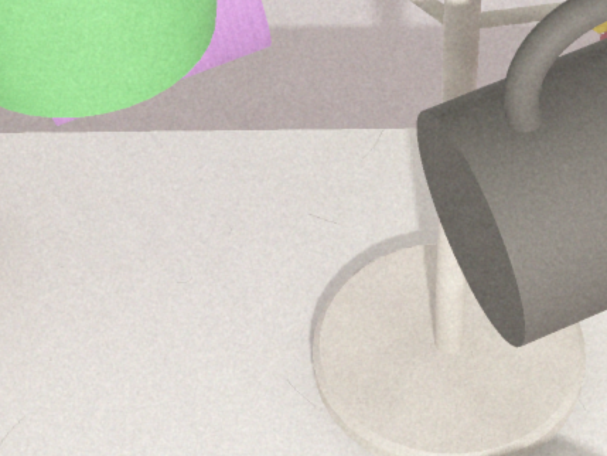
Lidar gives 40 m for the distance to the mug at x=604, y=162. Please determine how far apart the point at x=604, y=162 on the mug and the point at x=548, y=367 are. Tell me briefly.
roughly 24.1 centimeters

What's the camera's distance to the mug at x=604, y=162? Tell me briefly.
Roughly 40 centimeters. The 40 m figure must have the wrong number or unit.

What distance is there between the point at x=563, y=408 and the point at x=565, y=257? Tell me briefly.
That's roughly 22.7 centimeters.

